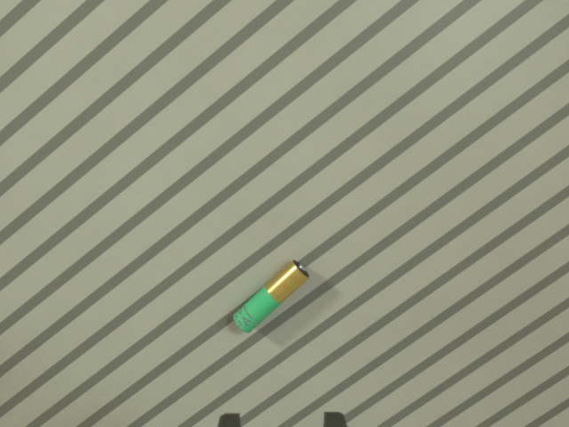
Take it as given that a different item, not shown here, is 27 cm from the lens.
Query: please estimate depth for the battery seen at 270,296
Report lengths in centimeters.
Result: About 28.9 cm.
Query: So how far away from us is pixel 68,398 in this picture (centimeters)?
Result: It's about 31.8 cm away.
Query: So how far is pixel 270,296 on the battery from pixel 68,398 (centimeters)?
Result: It comes to 14.9 cm.
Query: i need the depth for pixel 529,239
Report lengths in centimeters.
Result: It's roughly 29.9 cm from the lens.
